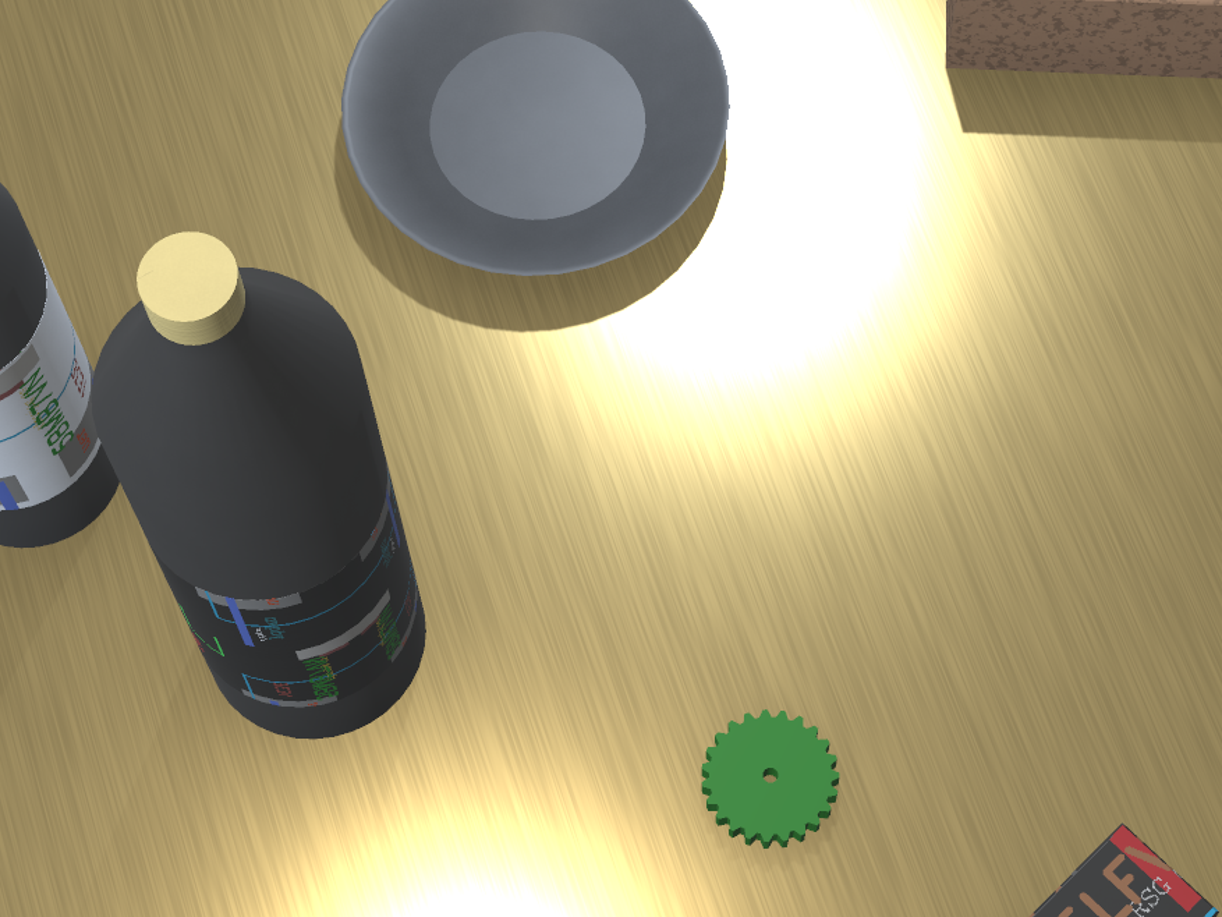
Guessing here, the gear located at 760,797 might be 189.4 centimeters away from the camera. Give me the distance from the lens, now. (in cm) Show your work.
Physical span ≈ 5.1 cm
Endpoints: (705, 779), (838, 779)
Apparent span = 838 - 705 = 133 px
Focal length ≈ 2800 px
Depth = focal length · physical span / apparent span = 2800 · 5.1 / 133 = 107.4 cm
